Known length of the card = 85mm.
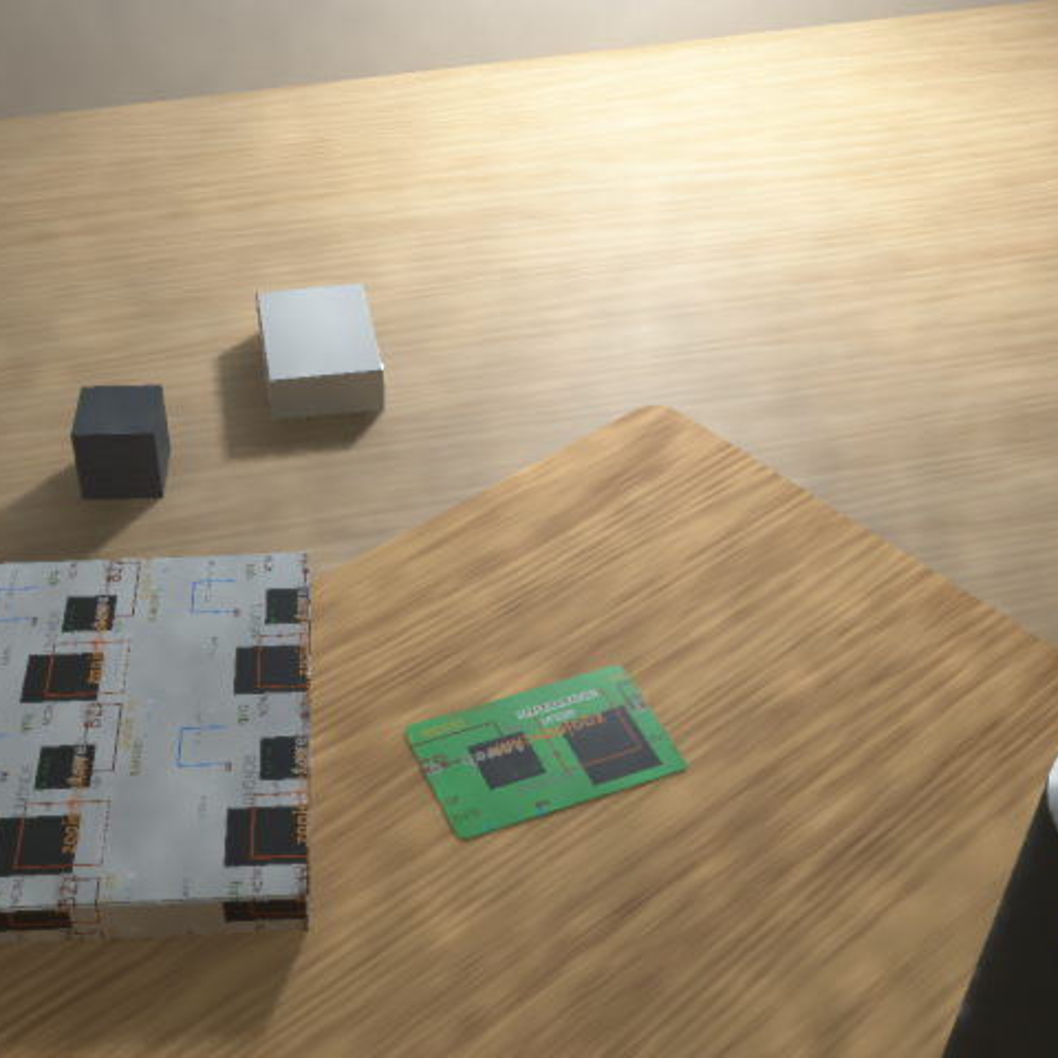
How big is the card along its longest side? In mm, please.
85mm
